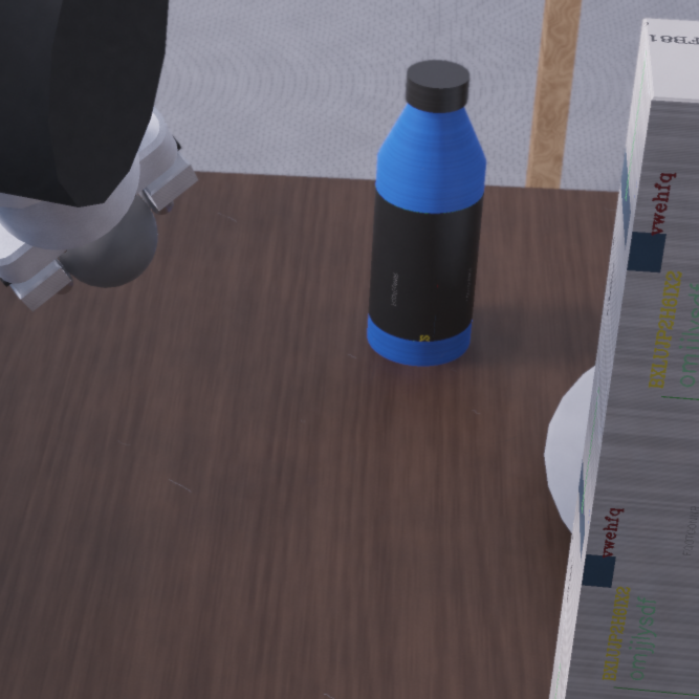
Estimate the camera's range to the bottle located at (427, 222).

96 centimeters.

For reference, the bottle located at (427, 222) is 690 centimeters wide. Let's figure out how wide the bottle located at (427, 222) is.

690 centimeters can't be right. It looks like about 5 centimeters.

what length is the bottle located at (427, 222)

15 centimeters.

